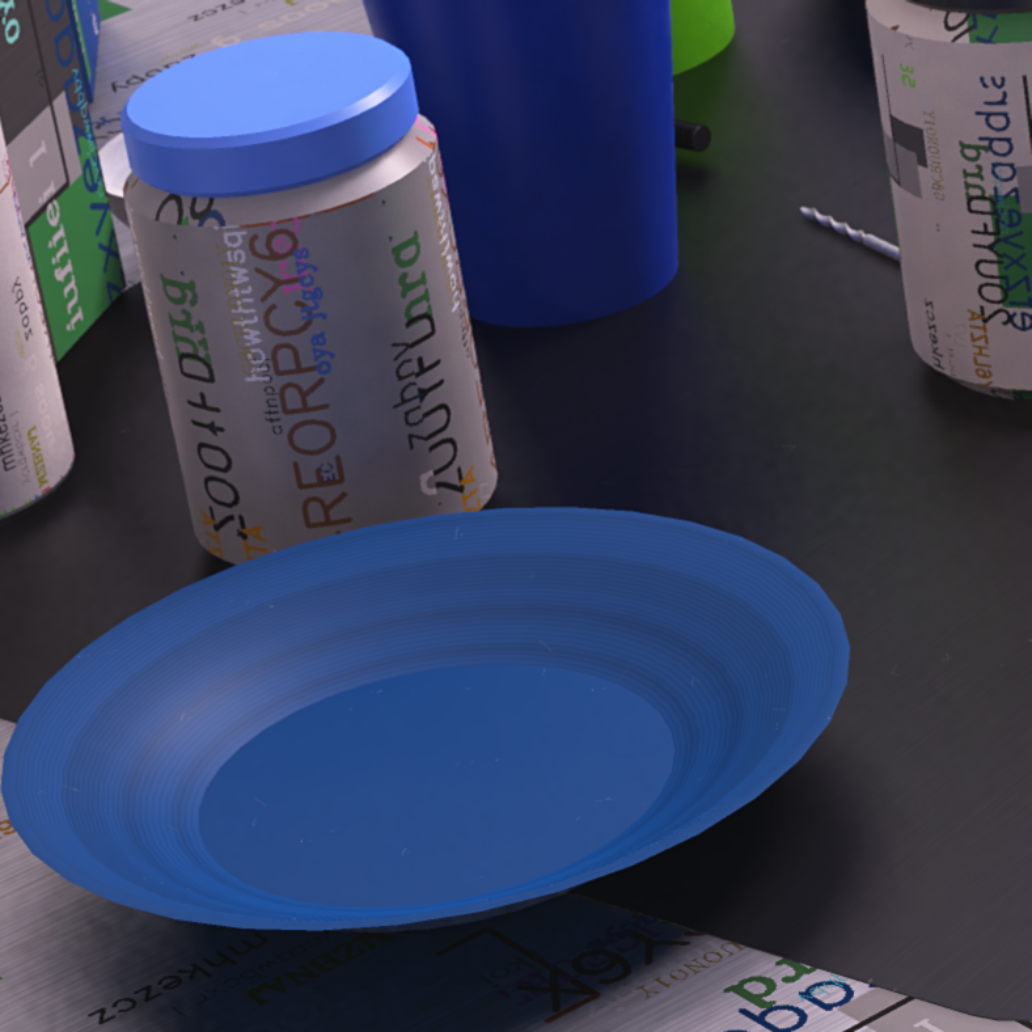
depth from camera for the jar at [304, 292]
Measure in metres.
approximately 1.002 metres
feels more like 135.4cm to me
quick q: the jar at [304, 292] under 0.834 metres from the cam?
no
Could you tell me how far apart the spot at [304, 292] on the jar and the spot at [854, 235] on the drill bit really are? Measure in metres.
approximately 0.222 metres
